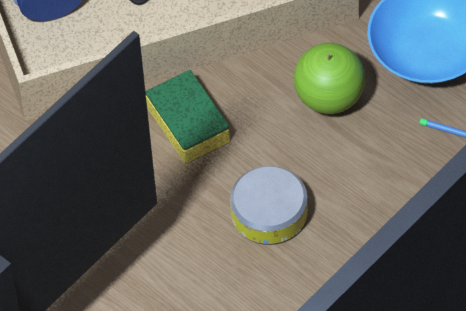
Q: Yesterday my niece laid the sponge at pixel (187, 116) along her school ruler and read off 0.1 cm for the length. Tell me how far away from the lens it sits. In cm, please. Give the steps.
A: 0.1 cm can't be right, so I'll go by the picture.
Physical span ~ 9.6 cm
Opposite edges: (164, 82), (211, 150)
Apparent span = sqrt((211 - 164)**2 + (150 - 82)**2) = 83 px
Focal length ~ 3570 px
Distance from the camera = focal length * physical span / apparent span = 3570 * 9.6 / 83 = 412.9 cm
